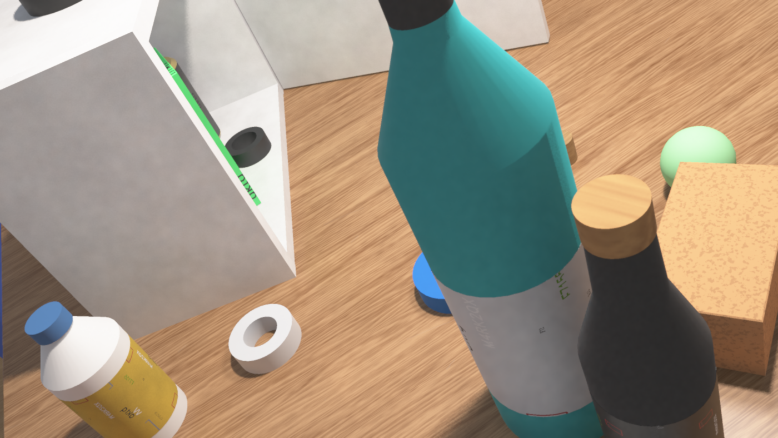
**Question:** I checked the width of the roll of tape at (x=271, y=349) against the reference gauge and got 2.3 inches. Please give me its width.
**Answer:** 2.3 inches

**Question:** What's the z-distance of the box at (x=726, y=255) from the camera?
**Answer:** approx. 18.2 inches

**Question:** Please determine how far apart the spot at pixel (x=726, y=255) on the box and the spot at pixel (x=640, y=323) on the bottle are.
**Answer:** approx. 7.5 inches

